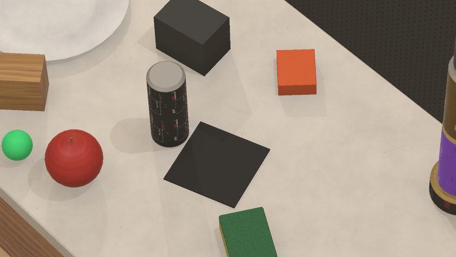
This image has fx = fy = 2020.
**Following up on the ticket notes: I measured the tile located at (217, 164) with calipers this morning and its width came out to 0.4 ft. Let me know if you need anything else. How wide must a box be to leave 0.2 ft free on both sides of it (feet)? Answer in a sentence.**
Going by the figure you gave, it's 0.8 ft.

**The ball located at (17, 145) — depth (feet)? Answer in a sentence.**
The ball located at (17, 145) sits 10.1 ft from the camera.

